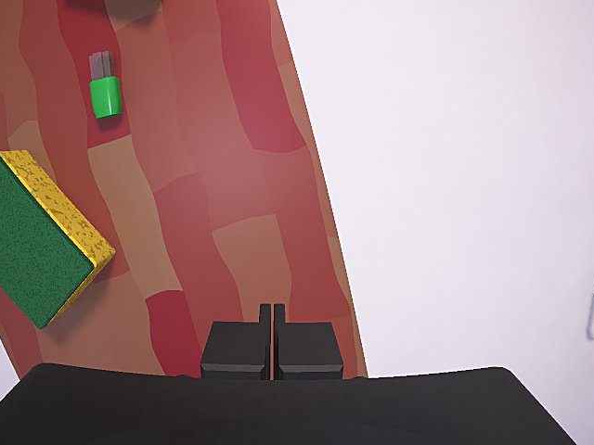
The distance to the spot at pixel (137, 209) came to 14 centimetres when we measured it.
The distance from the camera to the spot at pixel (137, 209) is 14 centimetres.
